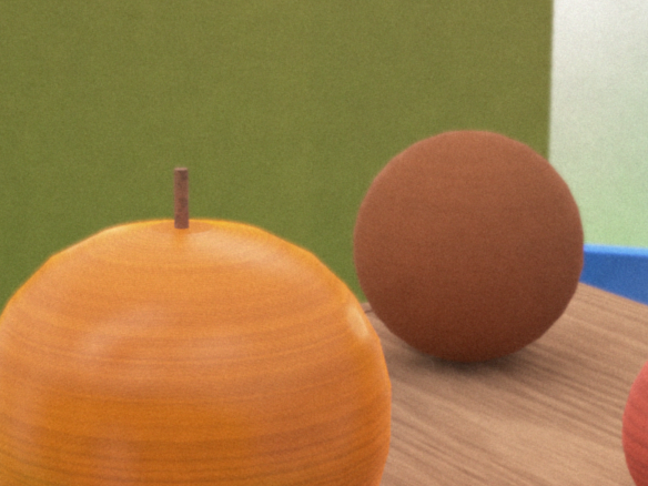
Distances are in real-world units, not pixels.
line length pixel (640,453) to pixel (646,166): 267 centimetres
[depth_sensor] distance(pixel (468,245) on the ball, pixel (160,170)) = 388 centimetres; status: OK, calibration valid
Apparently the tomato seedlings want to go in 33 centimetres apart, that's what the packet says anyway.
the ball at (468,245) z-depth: 46 centimetres
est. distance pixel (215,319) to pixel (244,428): 2 centimetres
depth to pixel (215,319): 31 centimetres
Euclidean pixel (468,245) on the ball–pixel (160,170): 388 centimetres
